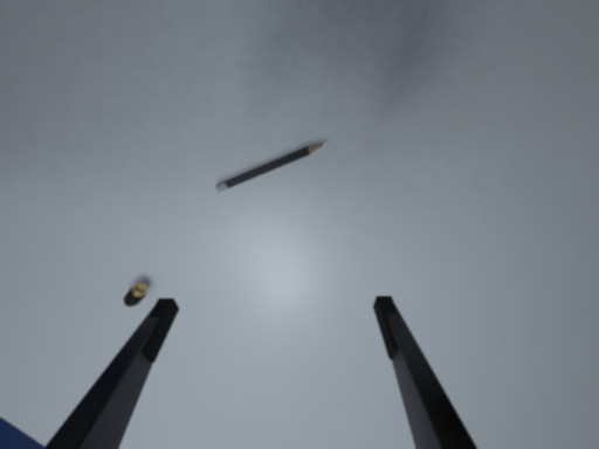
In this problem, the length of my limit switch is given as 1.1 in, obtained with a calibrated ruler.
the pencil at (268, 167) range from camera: 9.6 in.
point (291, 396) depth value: 14.1 in.
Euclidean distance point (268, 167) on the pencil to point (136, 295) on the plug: 9.5 in.
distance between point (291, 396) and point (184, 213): 12.9 in.
